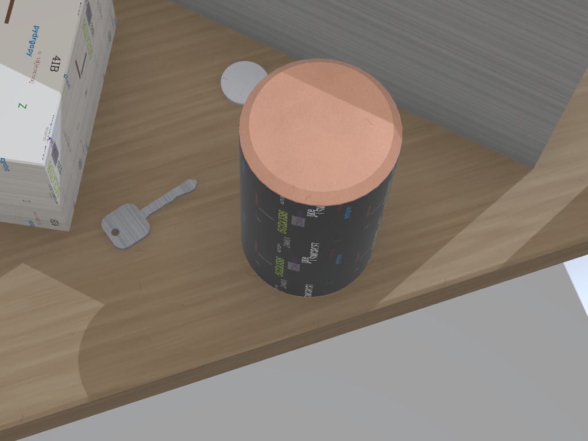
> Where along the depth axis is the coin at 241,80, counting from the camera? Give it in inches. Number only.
24.1
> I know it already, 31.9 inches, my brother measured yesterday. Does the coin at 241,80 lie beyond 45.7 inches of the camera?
no
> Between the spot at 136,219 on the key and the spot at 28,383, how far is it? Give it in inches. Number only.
4.9
